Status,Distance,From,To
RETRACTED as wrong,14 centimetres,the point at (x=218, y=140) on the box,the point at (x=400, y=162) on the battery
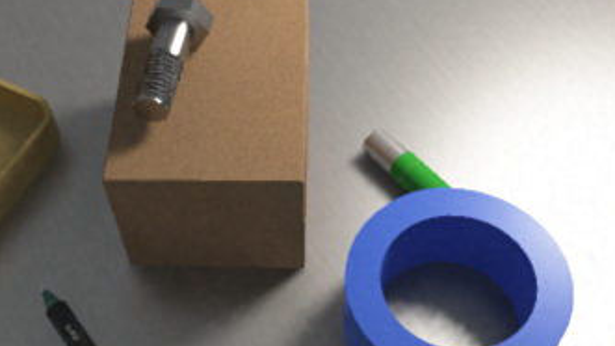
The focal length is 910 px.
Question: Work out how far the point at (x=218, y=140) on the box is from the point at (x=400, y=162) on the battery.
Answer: around 12.6 centimetres

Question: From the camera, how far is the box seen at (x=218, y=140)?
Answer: around 46.4 centimetres

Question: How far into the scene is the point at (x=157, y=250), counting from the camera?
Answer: around 50.6 centimetres

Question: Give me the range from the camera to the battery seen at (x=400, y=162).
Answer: around 54.1 centimetres

